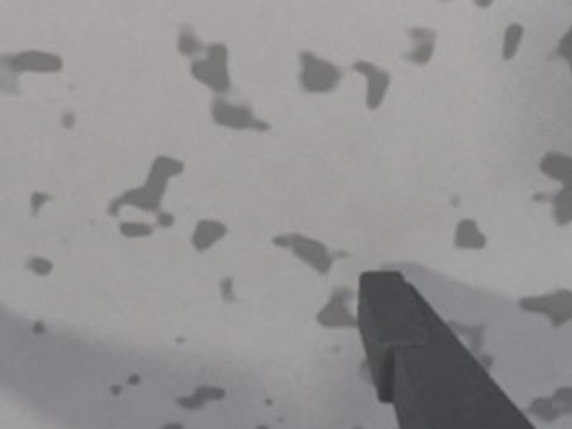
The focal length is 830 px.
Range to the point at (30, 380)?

13.8 cm

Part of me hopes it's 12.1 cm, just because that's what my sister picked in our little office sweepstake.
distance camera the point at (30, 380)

13.8 cm

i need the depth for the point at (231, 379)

14.1 cm

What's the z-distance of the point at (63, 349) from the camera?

13.6 cm

